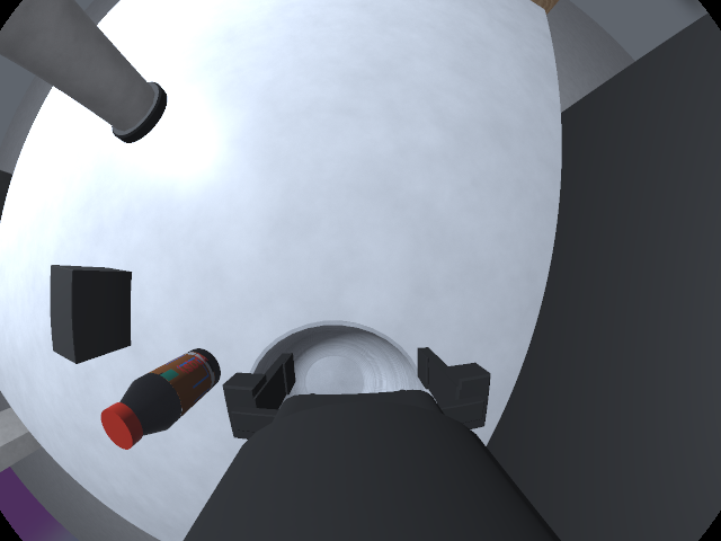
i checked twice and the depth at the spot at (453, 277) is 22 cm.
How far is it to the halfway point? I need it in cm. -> 11
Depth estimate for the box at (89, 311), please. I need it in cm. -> 13.5
